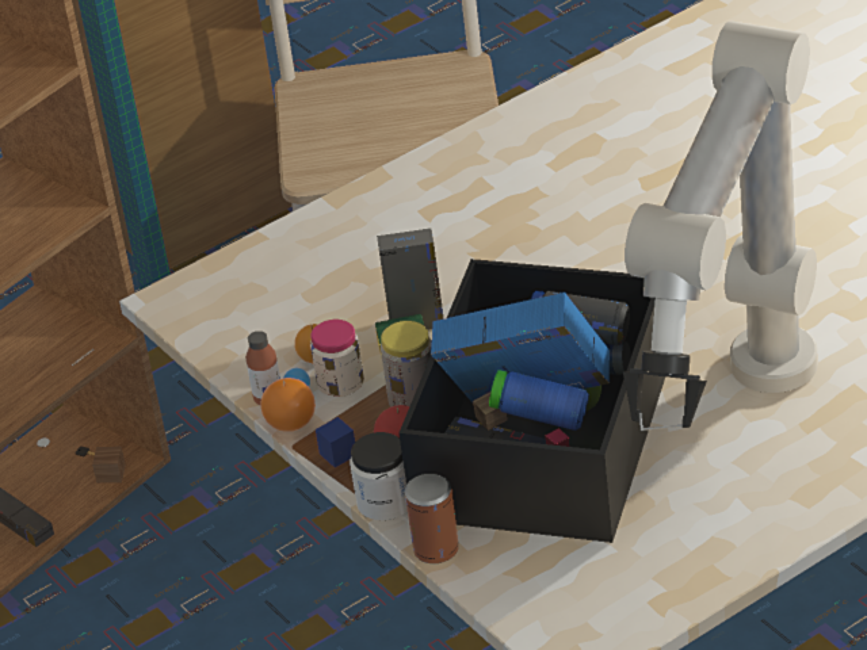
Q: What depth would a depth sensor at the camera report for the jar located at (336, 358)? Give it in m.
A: 4.44 meters.
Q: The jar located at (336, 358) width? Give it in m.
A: 0.07 meters.
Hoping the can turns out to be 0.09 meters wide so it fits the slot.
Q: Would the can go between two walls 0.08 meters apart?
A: Yes.
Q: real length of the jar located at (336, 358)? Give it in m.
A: 0.12 meters.
